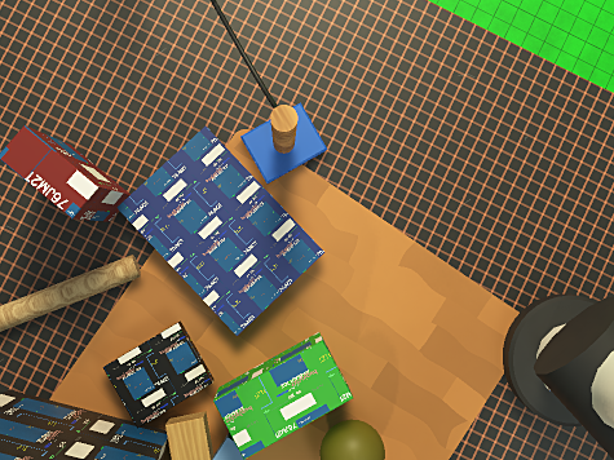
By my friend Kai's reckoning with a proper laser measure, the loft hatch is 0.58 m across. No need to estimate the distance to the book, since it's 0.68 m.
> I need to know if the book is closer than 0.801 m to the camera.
Yes
